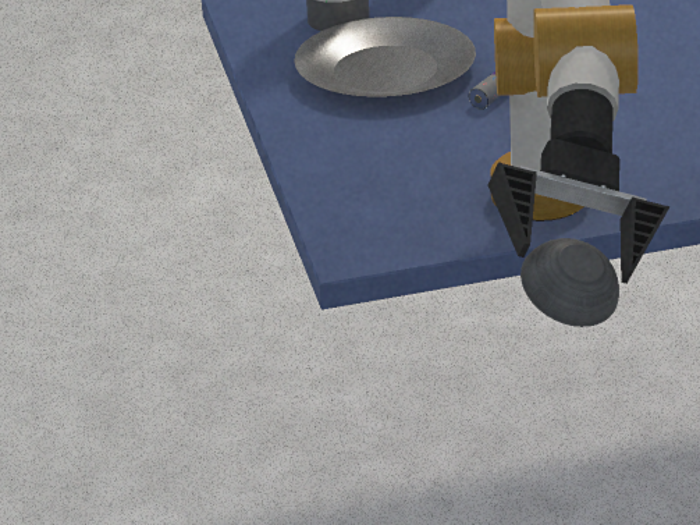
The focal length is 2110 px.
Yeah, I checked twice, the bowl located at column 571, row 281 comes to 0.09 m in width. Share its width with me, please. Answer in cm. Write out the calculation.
Actual size ≈ 9.0 cm (from the question)
Answer: 9.0 cm
